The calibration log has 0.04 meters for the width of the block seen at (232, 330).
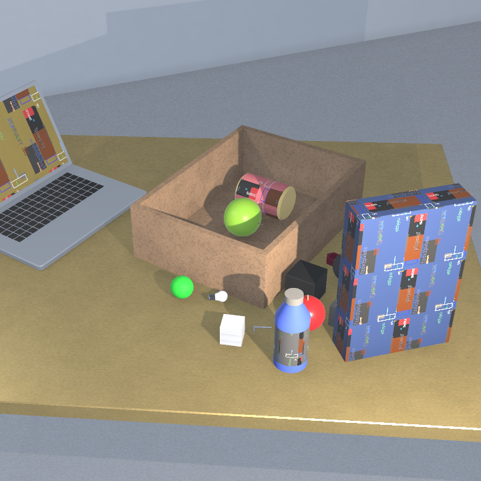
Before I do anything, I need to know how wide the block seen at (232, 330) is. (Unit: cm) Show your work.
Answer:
Physical span = 4.0 cm (given)
There's nothing to calculate: the width is 4.0 cm.
